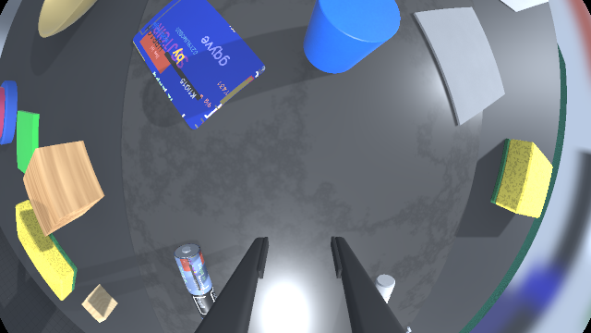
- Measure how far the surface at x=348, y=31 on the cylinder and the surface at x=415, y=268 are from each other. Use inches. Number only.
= 6.9
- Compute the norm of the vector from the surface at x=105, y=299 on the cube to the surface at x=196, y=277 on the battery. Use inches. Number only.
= 6.1
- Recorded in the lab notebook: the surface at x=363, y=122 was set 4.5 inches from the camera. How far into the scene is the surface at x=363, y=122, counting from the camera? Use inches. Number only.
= 4.5
